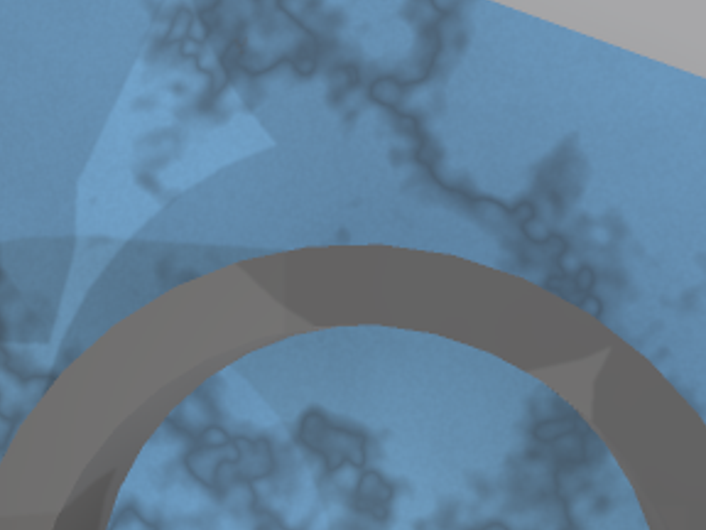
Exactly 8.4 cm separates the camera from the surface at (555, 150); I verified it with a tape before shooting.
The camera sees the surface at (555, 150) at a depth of 8.4 cm.
